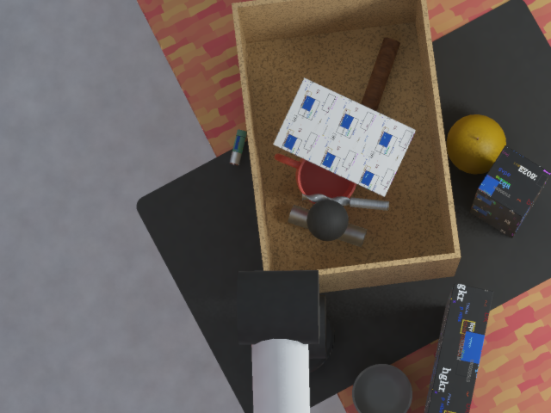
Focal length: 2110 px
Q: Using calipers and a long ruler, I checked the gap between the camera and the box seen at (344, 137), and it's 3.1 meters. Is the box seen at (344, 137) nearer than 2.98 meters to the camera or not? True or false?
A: False
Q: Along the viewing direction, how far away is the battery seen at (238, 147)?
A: Approximately 3.3 meters
